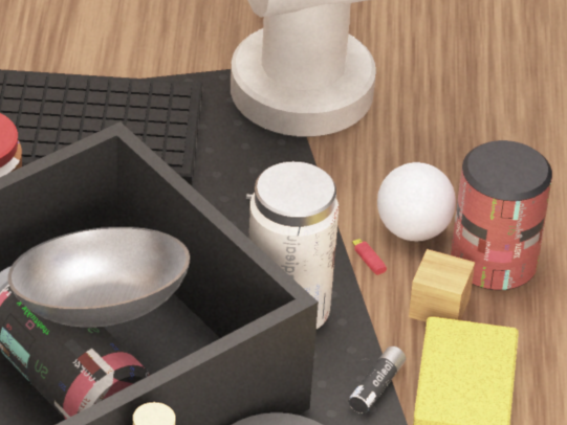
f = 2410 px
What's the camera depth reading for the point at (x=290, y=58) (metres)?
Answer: 2.14
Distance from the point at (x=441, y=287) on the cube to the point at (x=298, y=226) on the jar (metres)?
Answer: 0.15
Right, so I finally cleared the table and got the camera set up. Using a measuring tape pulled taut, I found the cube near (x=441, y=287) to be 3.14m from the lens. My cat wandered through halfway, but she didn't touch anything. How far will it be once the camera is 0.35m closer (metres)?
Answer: 2.79
